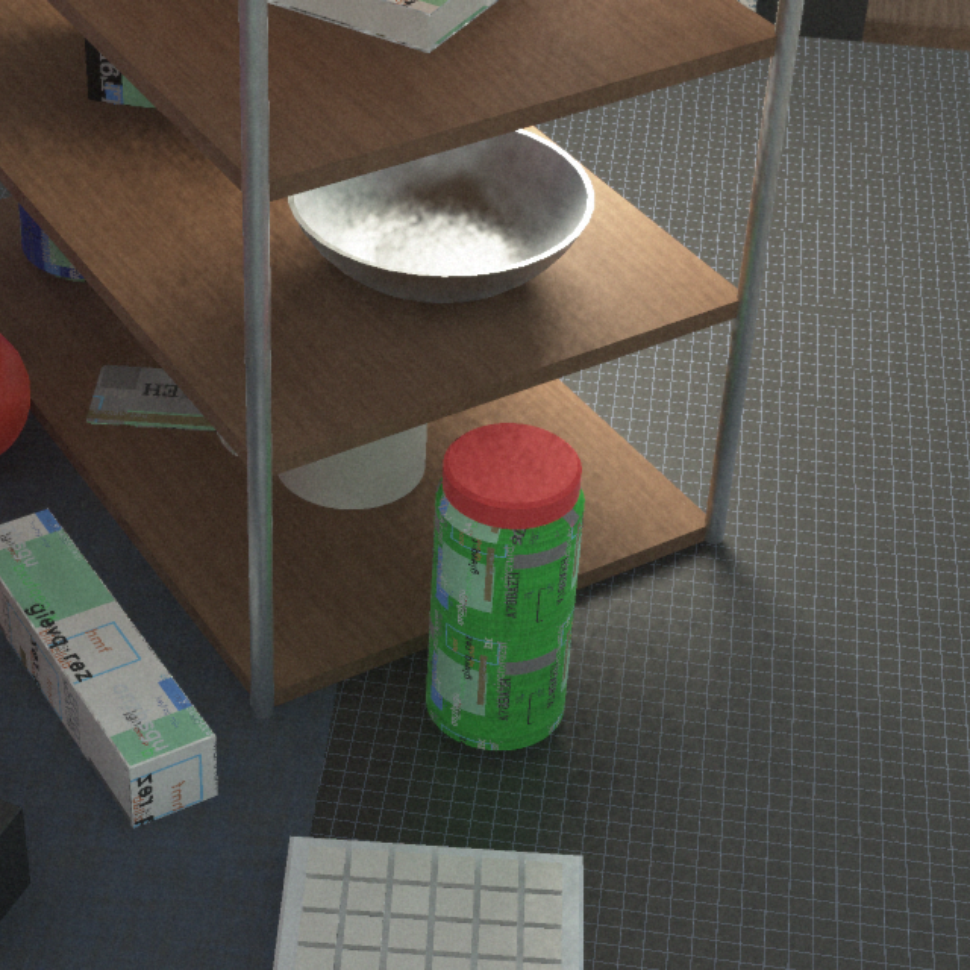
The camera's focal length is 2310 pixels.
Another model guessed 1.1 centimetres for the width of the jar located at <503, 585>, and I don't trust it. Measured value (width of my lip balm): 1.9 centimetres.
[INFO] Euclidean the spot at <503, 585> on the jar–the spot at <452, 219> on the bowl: 23 centimetres
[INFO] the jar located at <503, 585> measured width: 6.4 centimetres
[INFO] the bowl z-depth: 116 centimetres
